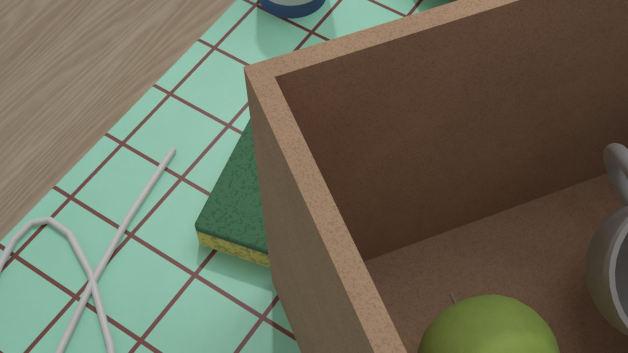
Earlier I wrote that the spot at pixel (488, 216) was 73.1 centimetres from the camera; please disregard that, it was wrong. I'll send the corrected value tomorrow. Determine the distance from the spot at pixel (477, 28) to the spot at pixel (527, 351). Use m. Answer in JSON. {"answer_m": 0.175}
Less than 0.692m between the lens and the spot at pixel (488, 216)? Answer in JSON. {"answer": true}
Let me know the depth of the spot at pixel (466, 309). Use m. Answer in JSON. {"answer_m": 0.482}
